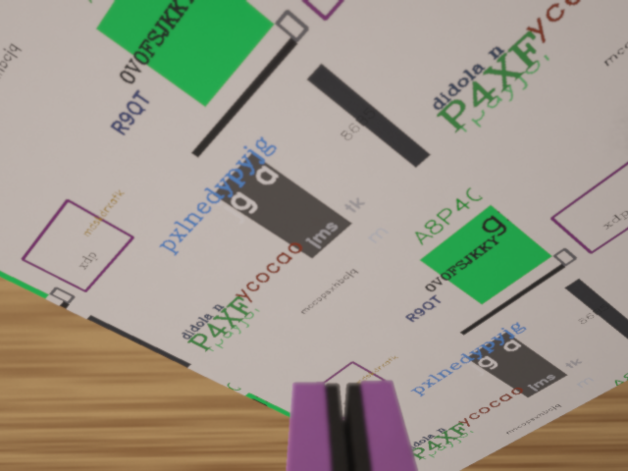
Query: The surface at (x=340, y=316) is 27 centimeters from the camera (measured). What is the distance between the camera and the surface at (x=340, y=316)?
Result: 27 centimeters
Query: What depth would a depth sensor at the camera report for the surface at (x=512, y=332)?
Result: 28.3 centimeters
